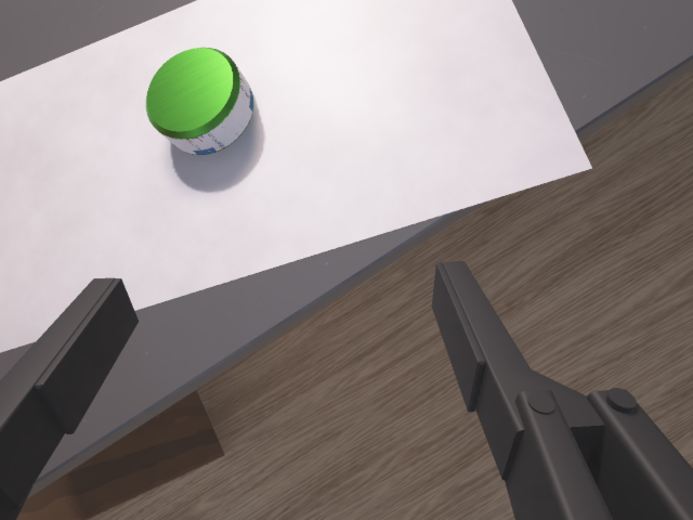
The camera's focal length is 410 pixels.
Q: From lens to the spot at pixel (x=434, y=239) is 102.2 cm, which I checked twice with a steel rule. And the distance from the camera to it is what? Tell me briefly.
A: The spot at pixel (x=434, y=239) has a depth from the camera of 102.2 cm.
